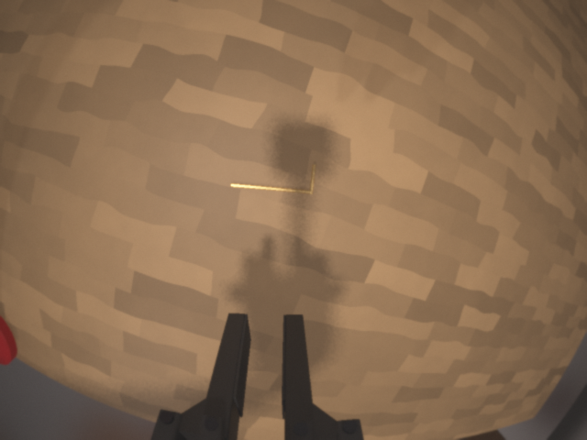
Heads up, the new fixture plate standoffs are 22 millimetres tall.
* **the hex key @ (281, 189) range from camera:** 252 millimetres
